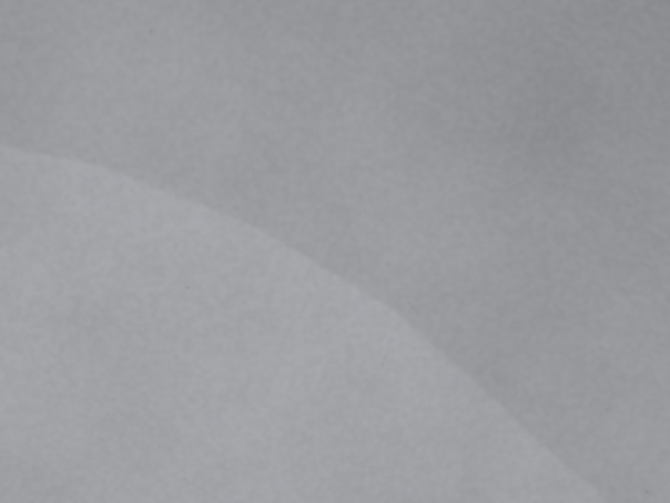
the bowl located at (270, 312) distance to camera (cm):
14
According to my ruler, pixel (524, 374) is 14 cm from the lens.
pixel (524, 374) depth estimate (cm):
14
